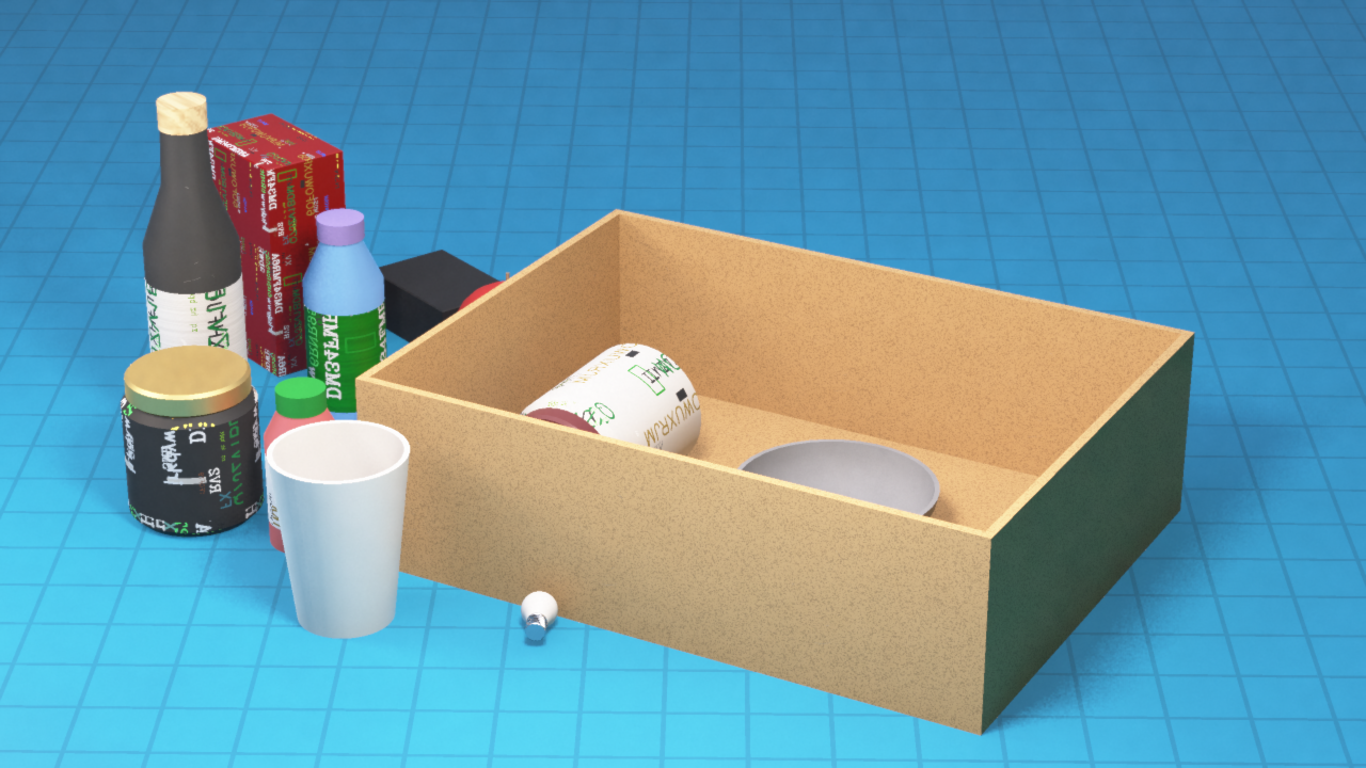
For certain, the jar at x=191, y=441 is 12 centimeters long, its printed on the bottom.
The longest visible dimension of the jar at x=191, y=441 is 12 centimeters.
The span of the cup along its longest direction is 13 centimeters.
